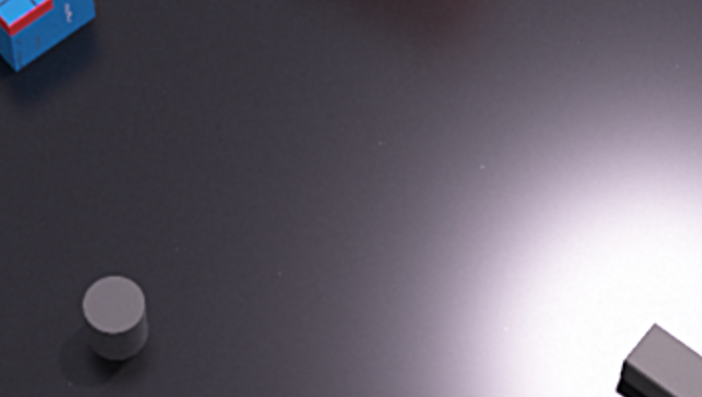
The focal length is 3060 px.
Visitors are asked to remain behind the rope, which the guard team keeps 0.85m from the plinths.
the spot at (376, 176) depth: 2.08m.
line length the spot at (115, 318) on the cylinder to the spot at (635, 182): 0.37m.
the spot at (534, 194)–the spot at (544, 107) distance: 0.07m.
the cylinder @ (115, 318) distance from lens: 1.98m.
